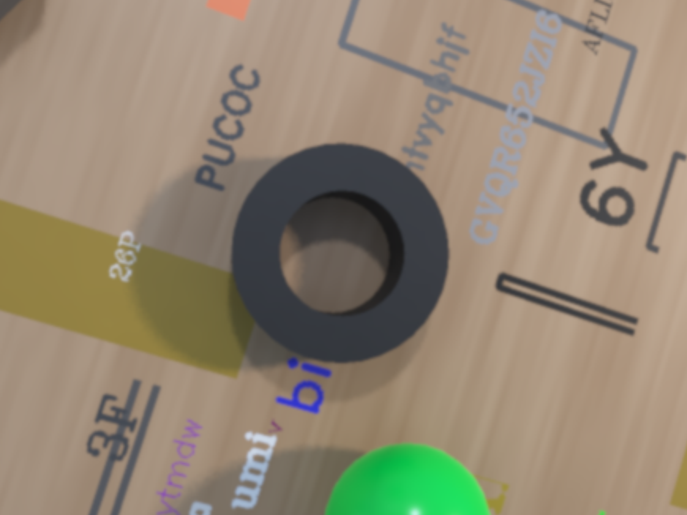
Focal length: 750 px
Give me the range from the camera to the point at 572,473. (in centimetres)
About 21.8 centimeters
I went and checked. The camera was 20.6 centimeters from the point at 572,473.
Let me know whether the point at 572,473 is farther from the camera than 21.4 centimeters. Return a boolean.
False
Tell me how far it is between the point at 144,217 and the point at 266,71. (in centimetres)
About 4.9 centimeters
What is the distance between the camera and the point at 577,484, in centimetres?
About 20.6 centimeters
